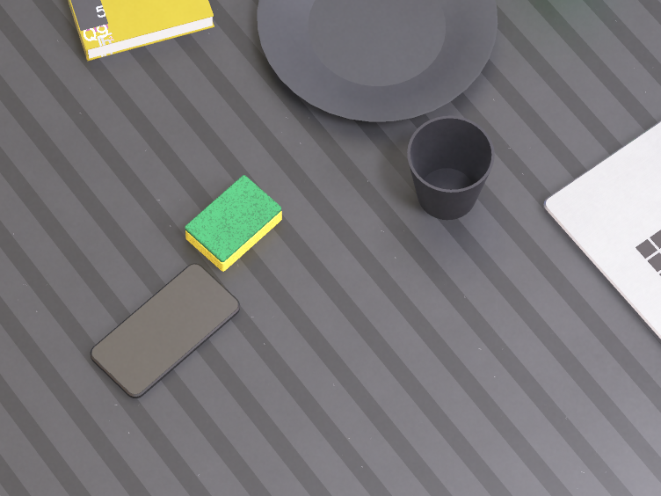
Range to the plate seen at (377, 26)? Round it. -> 295 centimeters
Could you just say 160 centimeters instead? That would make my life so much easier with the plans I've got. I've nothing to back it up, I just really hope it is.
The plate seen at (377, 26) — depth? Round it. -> 295 centimeters
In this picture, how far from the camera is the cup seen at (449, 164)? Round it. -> 287 centimeters
